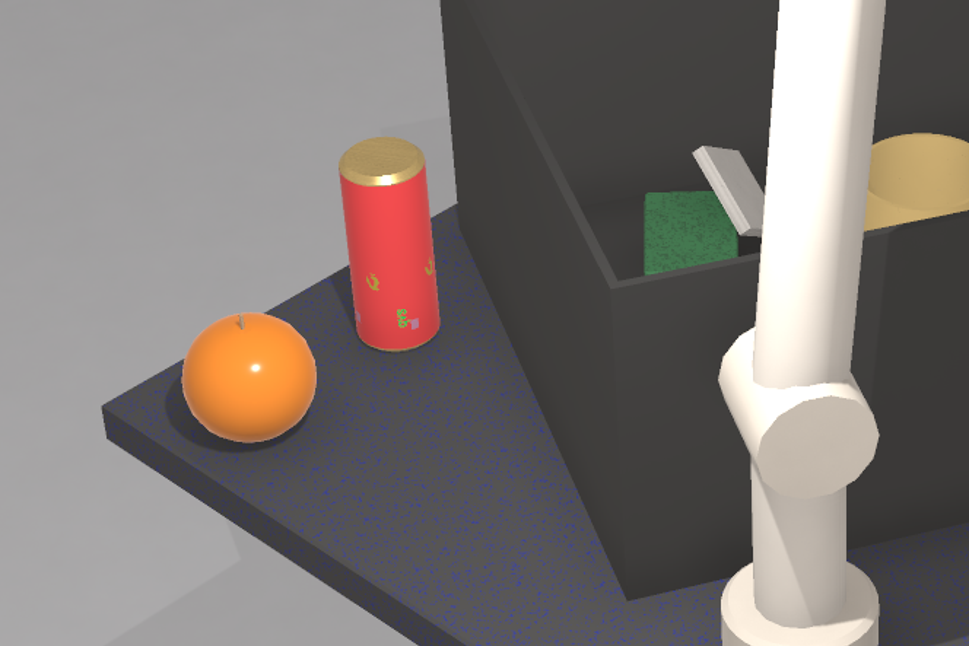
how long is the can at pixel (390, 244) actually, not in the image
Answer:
0.14 m.
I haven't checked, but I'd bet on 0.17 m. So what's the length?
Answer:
0.14 m.
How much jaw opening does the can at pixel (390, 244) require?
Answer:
0.05 m.
